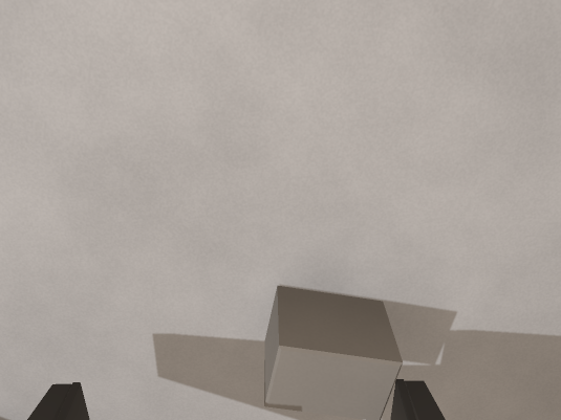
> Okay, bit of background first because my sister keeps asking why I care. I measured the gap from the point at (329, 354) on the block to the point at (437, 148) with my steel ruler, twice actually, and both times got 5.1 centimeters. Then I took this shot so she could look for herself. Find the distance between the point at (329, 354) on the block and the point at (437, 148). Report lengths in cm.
The straight-line distance between the point at (329, 354) on the block and the point at (437, 148) is 5.1 centimeters.
